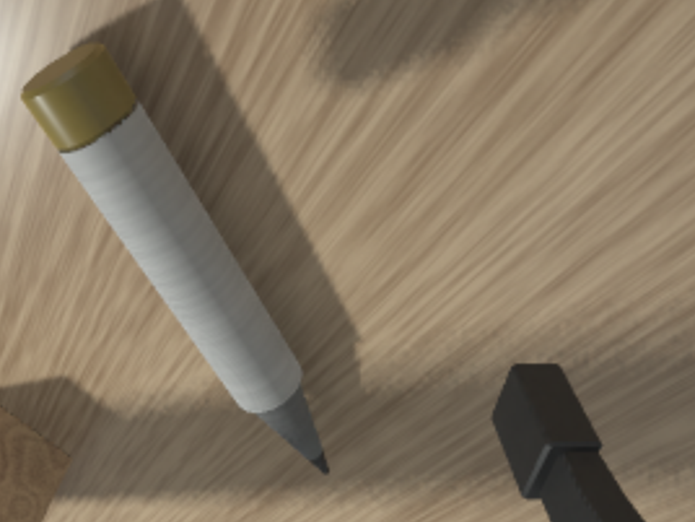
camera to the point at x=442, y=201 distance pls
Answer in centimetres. roughly 13.2 cm
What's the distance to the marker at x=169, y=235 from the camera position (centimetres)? roughly 12.5 cm
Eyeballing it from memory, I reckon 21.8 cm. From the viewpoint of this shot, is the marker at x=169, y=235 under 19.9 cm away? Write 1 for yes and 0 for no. 1
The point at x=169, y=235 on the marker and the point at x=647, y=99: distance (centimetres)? roughly 8.1 cm
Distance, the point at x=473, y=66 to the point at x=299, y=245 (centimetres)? roughly 4.9 cm
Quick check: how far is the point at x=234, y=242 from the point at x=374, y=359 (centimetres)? roughly 4.4 cm
